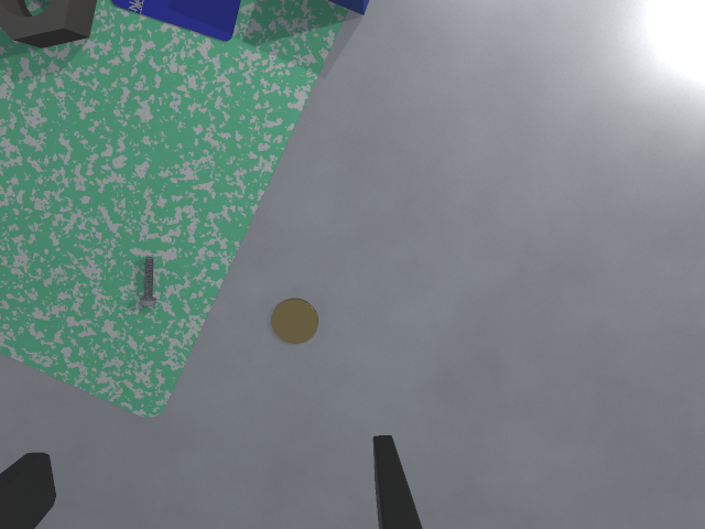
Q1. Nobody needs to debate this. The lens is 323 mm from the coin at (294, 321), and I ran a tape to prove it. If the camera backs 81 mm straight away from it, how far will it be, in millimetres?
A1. 404 mm

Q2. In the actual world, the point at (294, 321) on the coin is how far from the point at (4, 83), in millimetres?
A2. approx. 211 mm

